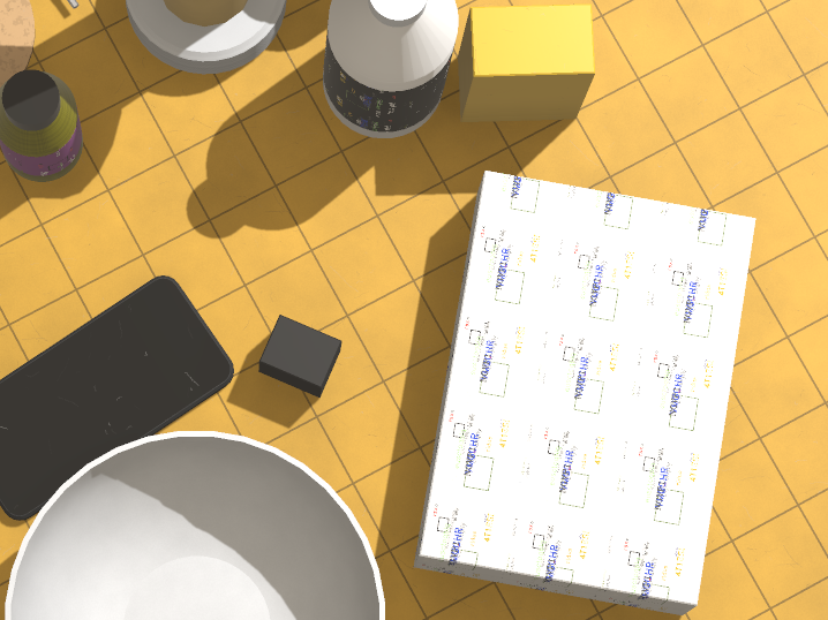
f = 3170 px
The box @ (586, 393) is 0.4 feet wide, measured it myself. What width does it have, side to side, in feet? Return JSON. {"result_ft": 0.4}
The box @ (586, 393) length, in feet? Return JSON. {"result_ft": 0.6}
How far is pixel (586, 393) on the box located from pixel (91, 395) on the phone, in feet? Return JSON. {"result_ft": 0.7}
